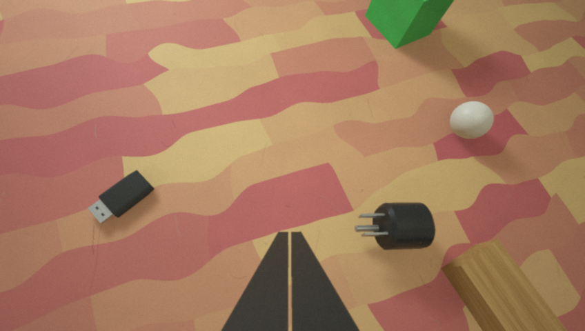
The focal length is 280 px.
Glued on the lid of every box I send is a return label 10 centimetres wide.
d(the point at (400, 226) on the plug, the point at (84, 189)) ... 21.5 centimetres.
